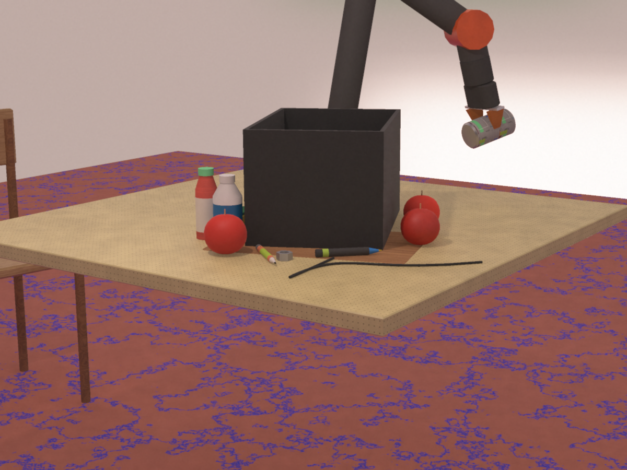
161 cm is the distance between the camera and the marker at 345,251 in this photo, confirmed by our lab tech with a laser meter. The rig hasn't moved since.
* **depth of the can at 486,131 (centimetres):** 214
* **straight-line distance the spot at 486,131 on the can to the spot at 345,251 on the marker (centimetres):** 65
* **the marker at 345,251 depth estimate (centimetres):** 161
